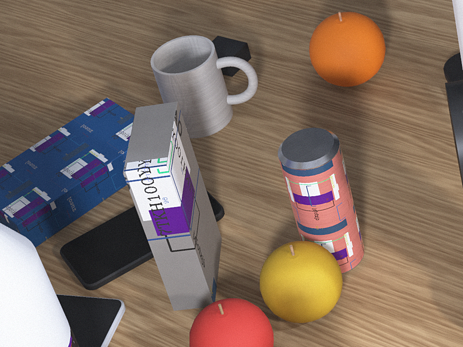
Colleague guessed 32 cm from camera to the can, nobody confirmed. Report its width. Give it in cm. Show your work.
Distance ≈ 116.7 cm
Endpoints: (292, 209), (351, 193)
Size in the image = sqrt((351 - 292)^2 + (209 - 193)^2) = 61 px
Focal length ≈ 1360 px
Real size = distance * size in the image / focal length = 116.7 * 61 / 1360 = 5.2 cm
